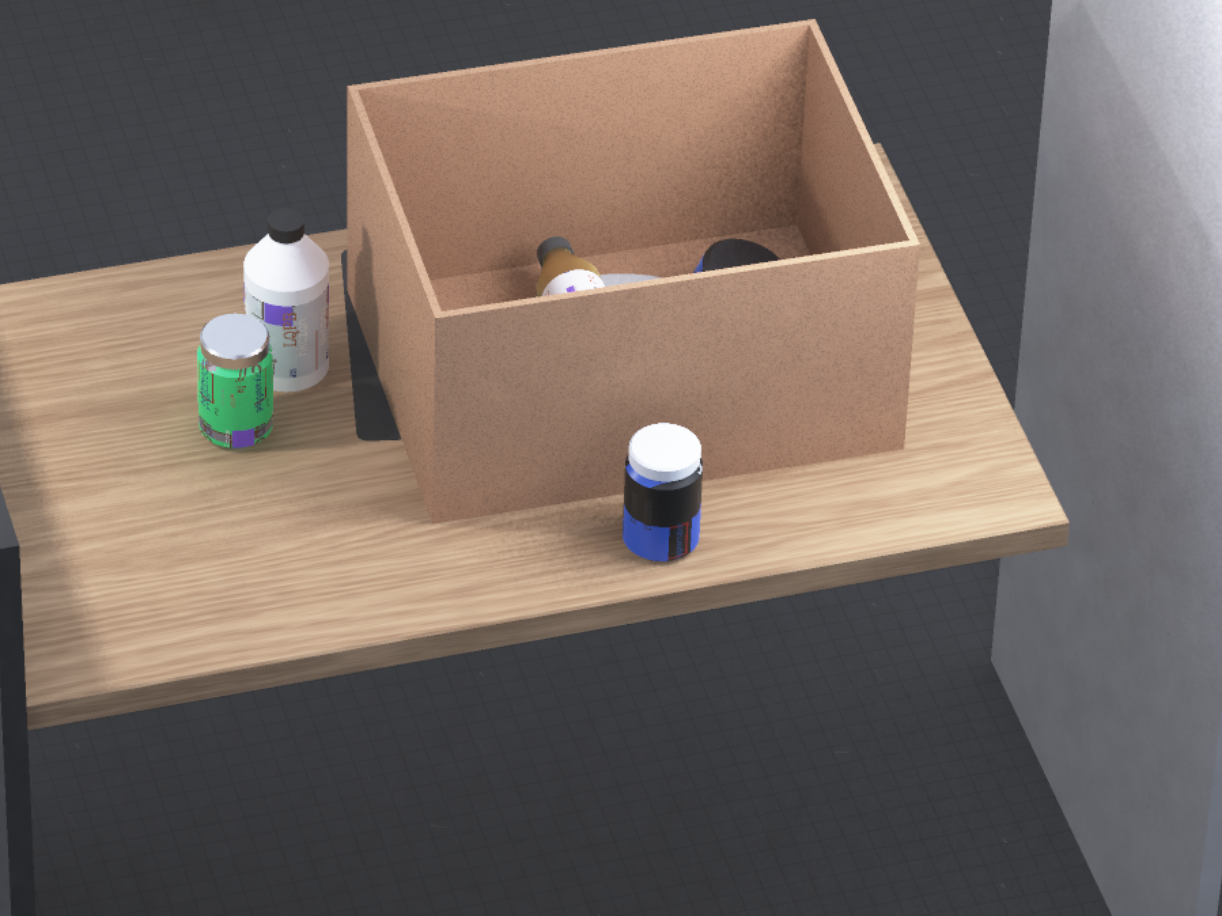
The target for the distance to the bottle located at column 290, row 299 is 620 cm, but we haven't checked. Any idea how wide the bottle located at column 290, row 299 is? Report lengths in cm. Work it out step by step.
Distance: about 534.9 cm
Edges: (245, 299), (328, 299)
Span in pixels = 328 - 245 = 83 px
Focal length: about 6530 px
Physical span = distance * span in pixels / focal length = 534.9 * 83 / 6530 = 6.8 cm
